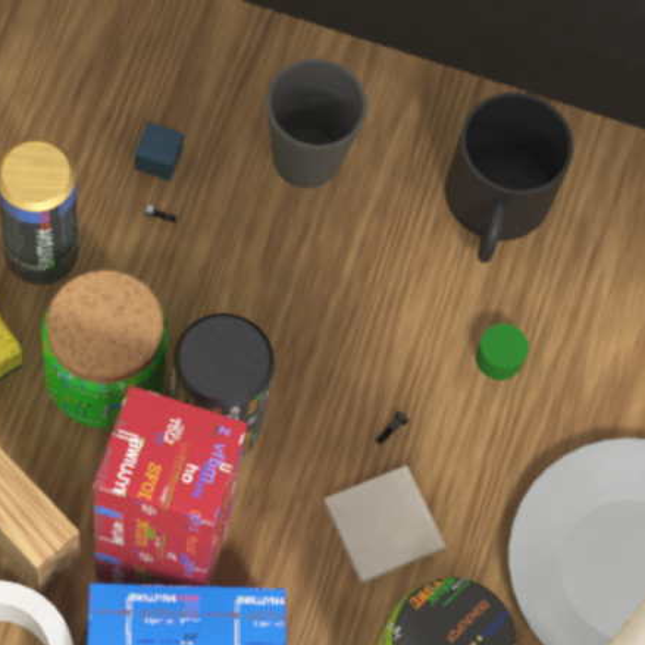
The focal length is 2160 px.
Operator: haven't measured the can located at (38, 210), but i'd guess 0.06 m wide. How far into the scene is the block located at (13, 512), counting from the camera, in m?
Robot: 1.42 m.
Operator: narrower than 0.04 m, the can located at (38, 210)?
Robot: No.
